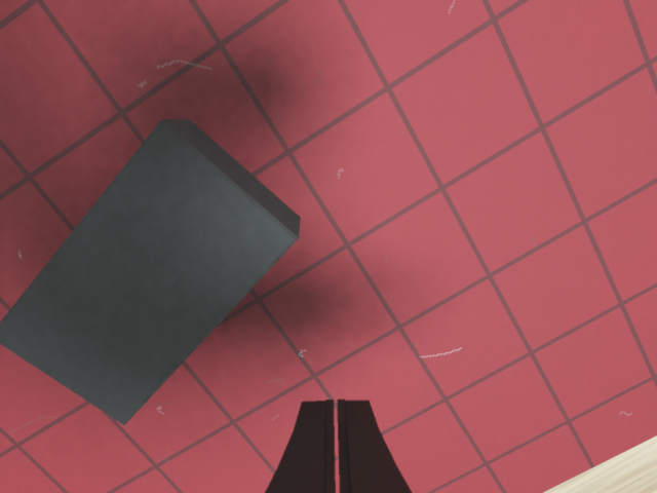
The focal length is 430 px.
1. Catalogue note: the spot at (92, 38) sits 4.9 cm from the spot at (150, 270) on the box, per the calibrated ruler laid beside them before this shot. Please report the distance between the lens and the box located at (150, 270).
8 cm
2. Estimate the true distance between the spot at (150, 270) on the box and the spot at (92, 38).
4.9 cm
